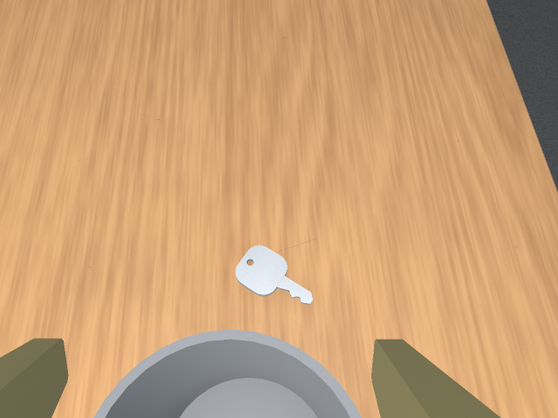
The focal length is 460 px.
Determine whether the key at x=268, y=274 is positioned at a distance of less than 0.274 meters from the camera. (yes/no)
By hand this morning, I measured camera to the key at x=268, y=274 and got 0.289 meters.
No.
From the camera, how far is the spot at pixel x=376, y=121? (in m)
0.346 meters.
